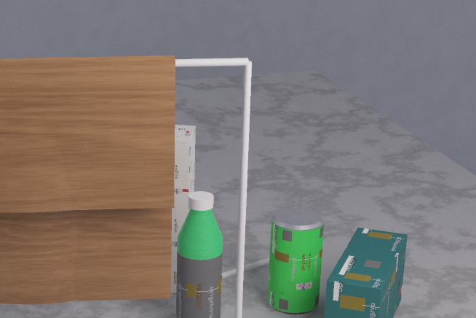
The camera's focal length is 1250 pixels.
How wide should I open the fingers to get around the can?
0.06 m
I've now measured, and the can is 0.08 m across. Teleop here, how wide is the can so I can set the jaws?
0.08 m
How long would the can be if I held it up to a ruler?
0.16 m
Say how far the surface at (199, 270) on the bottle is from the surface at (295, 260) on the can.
0.17 m
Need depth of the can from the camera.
1.92 m
